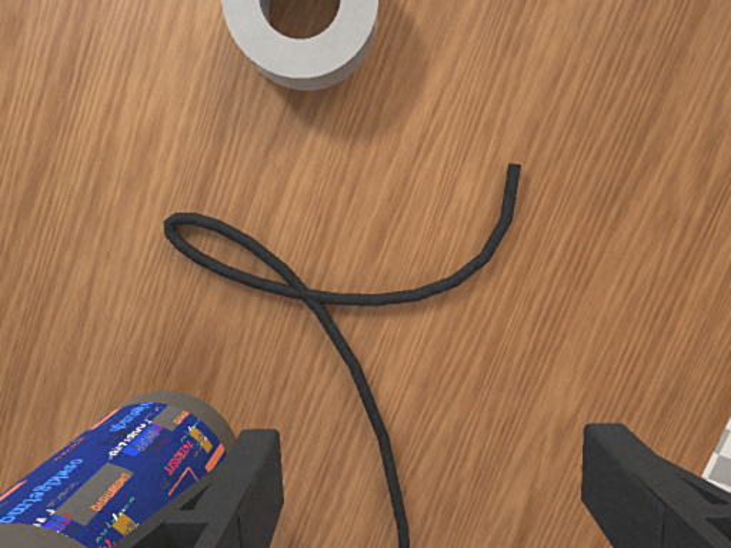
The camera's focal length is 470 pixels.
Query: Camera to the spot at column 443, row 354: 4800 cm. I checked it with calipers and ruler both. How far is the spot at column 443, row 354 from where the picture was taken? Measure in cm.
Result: That 4800 cm doesn't fit this picture. I'd estimate 22 cm.
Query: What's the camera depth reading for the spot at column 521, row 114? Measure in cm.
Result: Roughly 20.6 cm
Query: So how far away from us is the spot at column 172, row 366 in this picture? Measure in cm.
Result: Roughly 22.3 cm
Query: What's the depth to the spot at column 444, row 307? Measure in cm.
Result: Roughly 21.8 cm
